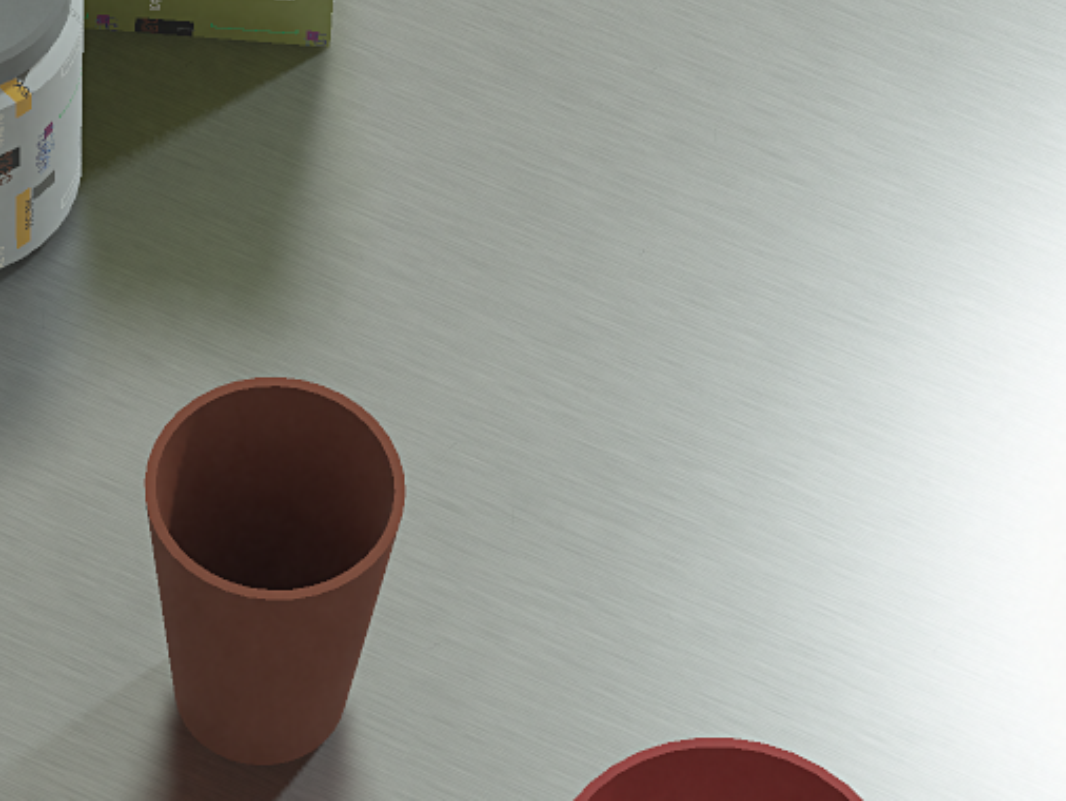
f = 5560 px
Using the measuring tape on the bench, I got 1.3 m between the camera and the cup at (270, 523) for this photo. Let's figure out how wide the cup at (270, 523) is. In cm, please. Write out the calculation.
Depth = 130.0 cm (given)
Opposite edges: (150, 534), (376, 602)
Size in pixels = √((376 - 150)² + (602 - 534)²) = 236 px
Real size = depth × size in pixels / focal length = 130.0 × 236 / 5560 = 5.5 cm
